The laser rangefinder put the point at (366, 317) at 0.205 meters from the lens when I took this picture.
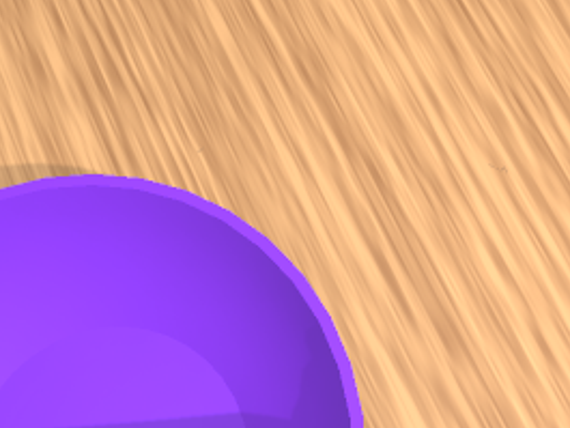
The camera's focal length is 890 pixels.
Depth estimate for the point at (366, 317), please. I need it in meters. 0.205 meters
